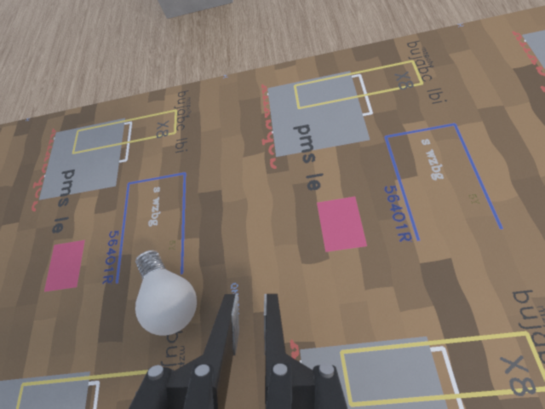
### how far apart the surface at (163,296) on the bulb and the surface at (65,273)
About 9.9 centimeters.

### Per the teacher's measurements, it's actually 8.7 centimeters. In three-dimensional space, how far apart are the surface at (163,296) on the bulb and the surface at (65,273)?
8.7 centimeters.

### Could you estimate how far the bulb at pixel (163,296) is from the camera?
About 13.4 centimeters.

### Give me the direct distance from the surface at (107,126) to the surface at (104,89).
About 158.5 centimeters.

